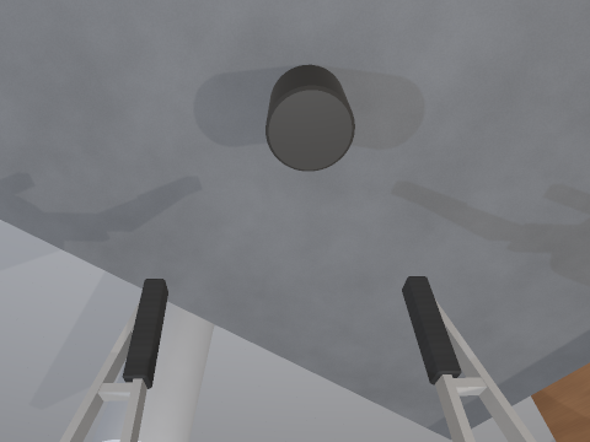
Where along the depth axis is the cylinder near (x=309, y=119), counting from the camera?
The distance between the lens and the cylinder near (x=309, y=119) is 6.5 inches.
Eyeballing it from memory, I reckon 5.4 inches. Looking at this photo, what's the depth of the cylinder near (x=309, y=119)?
The range from the camera to the cylinder near (x=309, y=119) is 6.5 inches.
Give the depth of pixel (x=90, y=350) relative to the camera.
Relative to the camera, pixel (x=90, y=350) sits at a depth of 47.8 inches.
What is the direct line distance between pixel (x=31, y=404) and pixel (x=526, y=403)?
The straight-line distance between pixel (x=31, y=404) and pixel (x=526, y=403) is 65.8 inches.
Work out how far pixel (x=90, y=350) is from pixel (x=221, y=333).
Measured in 3D, the distance from pixel (x=90, y=350) to pixel (x=221, y=333) is 17.1 inches.
